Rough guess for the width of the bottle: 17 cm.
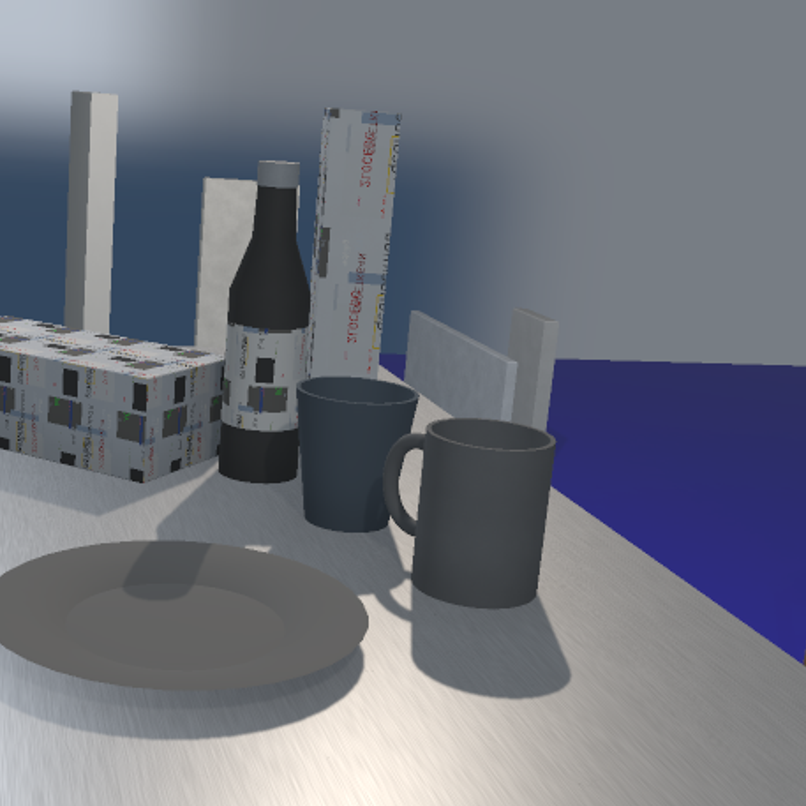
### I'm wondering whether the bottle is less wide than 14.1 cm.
Yes.

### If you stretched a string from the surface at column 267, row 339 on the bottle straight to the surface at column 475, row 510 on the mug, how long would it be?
~25.5 cm.

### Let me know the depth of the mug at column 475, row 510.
~72 cm.

